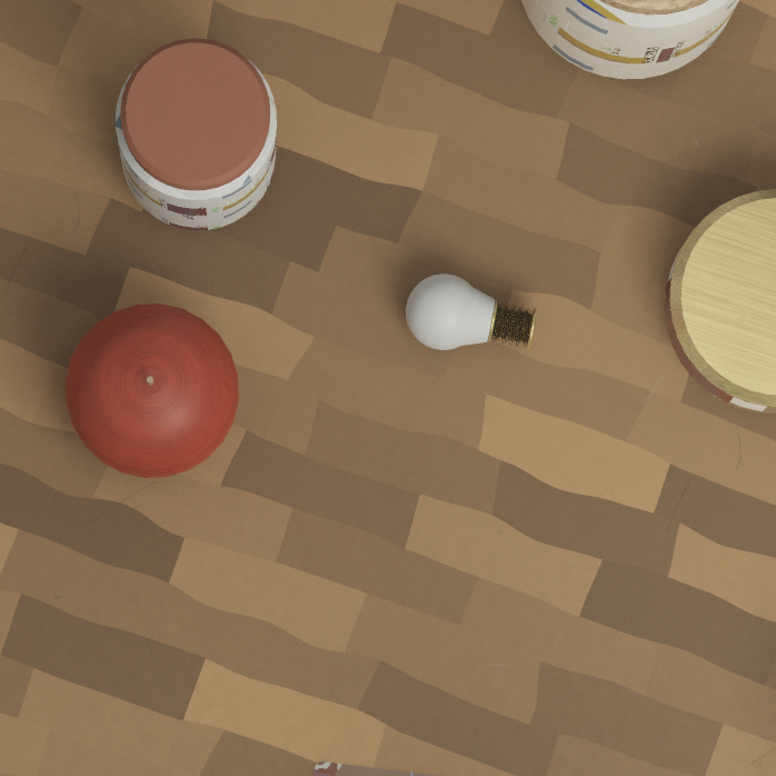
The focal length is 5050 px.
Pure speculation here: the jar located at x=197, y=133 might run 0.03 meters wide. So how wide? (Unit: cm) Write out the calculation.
Distance ≈ 188.6 cm
Edges: (117, 133), (276, 133)
Size in pixels = 276 − 117 = 159 px
True size = distance × size in pixels ÷ focal length = 188.6 × 159 ÷ 5050 = 5.9 cm
